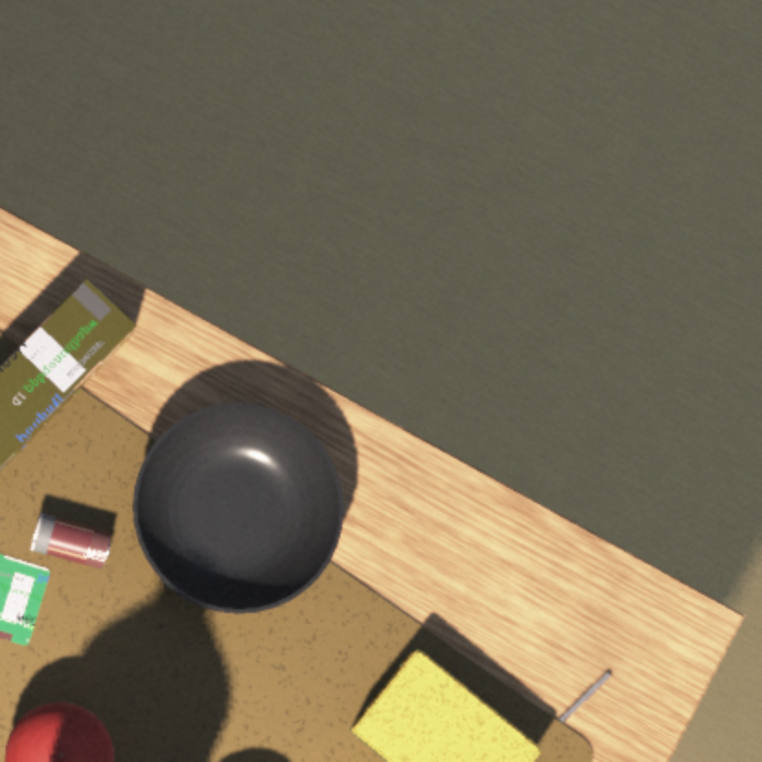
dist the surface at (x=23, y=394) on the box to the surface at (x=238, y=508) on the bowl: 17 cm
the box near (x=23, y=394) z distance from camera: 229 cm
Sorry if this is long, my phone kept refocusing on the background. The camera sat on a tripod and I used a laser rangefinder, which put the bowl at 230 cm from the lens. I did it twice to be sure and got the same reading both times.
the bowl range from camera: 230 cm
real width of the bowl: 14 cm
